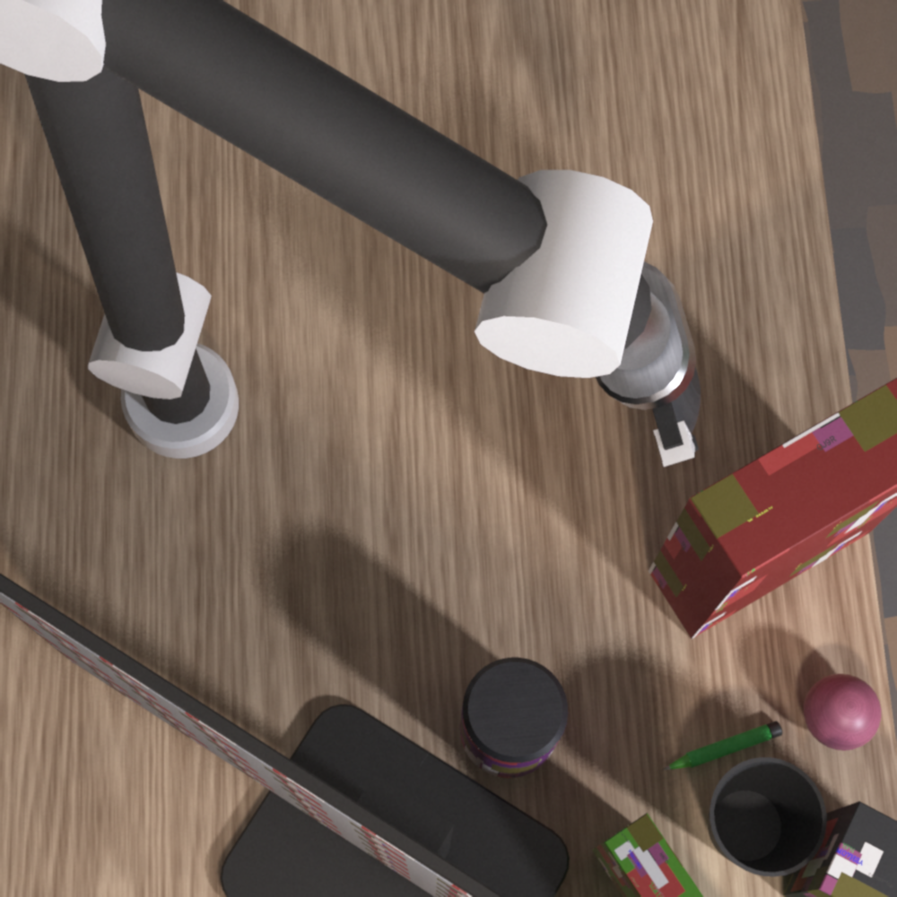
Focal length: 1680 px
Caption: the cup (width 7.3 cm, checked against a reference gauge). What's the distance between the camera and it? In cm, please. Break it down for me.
Actual span = 7.3 cm (your figure)
Opposite edges: (715, 790), (821, 843)
Span in pixels = sqrt((821 - 715)^2 + (843 - 790)^2) = 119 px
Depth = focal length * actual span / span in pixels = 1680 * 7.3 / 119 = 103.1 cm
